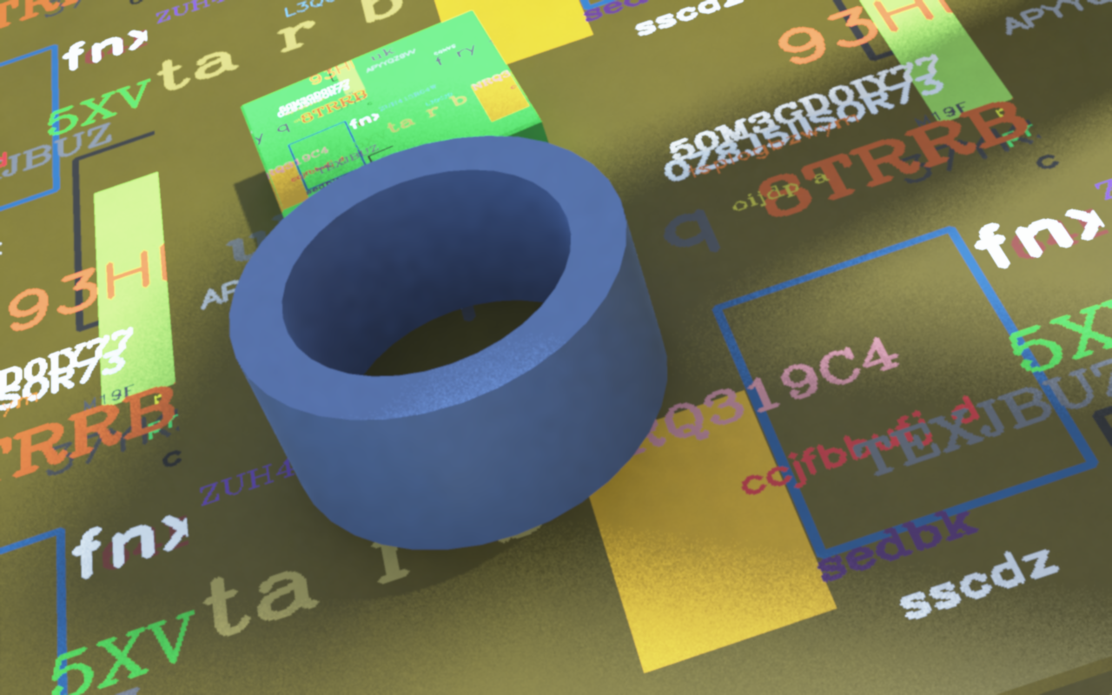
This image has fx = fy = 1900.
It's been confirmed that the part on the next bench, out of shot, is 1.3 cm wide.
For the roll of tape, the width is 10 cm.
